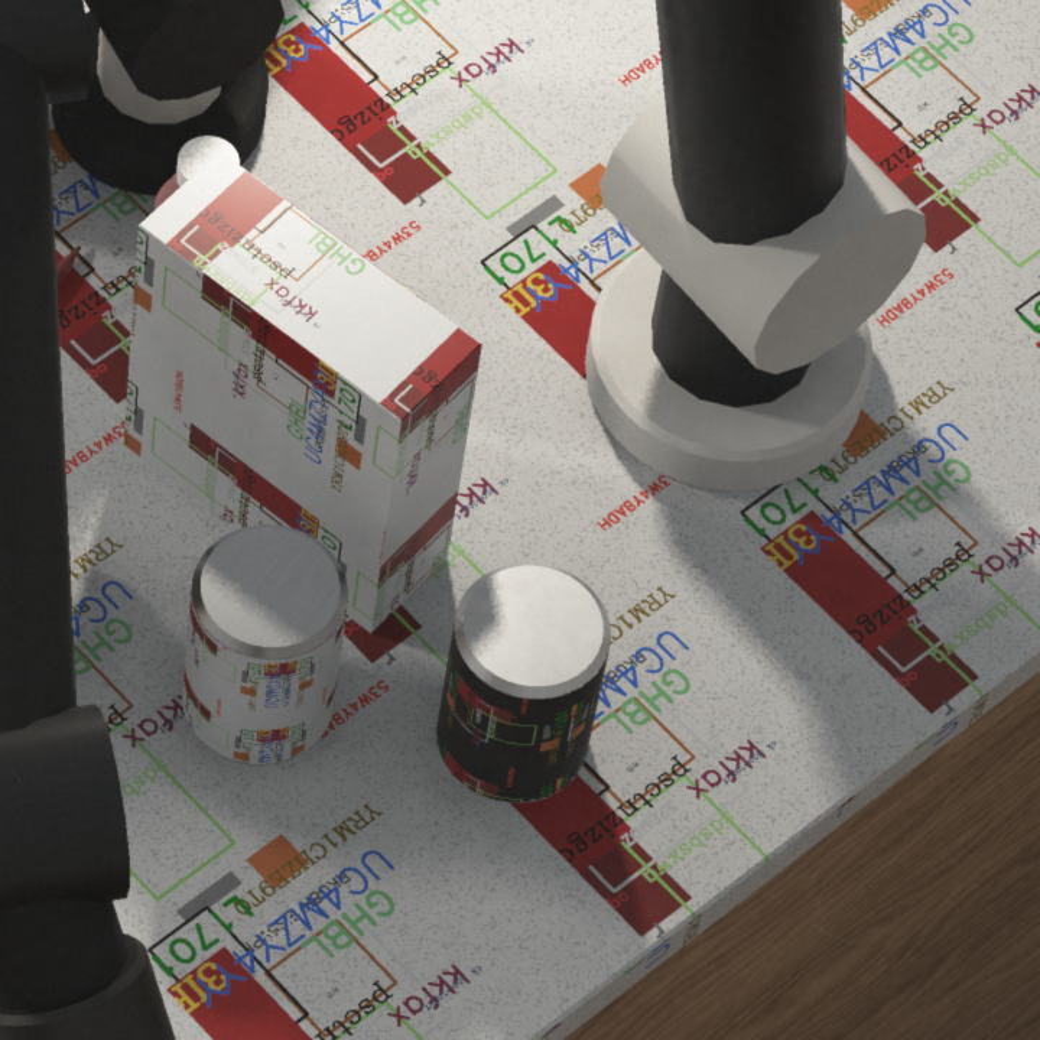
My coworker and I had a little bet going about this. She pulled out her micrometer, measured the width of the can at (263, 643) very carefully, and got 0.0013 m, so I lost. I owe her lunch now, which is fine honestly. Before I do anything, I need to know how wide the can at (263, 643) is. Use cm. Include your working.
0.0013 m can't be right, so I'll go by the picture.
Depth ≈ 265.5 cm
Opposite edges: (186, 634), (339, 654)
Size in the image = sqrt((339 - 186)^2 + (654 - 634)^2) = 154 px
Focal length ≈ 5620 px
True size = depth * size in the image / focal length = 265.5 * 154 / 5620 = 7.3 cm
